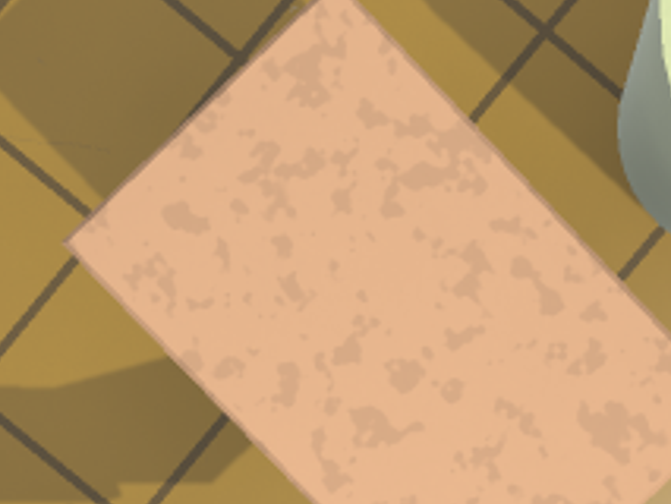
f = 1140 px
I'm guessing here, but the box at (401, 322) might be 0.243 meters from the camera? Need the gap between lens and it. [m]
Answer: The box at (401, 322) sits about 0.14 meters away.
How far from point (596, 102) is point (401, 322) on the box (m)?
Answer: Somewhere around 0.088 meters.
